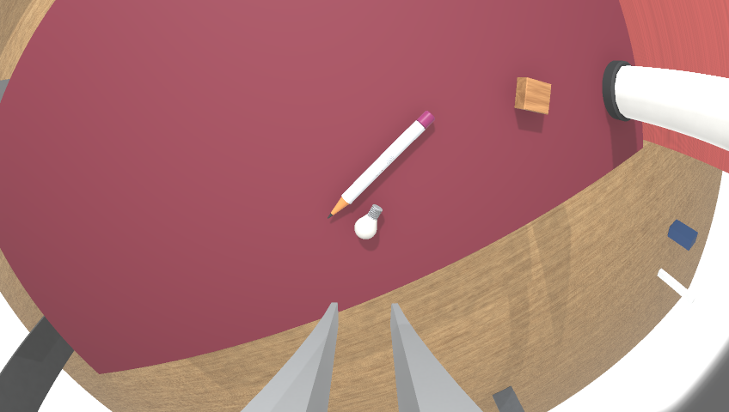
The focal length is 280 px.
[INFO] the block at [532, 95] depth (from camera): 24.2 centimetres
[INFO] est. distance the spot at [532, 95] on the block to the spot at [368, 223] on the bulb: 22.4 centimetres
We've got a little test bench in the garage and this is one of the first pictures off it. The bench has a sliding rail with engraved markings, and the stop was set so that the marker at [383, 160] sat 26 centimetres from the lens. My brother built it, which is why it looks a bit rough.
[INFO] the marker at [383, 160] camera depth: 26 centimetres
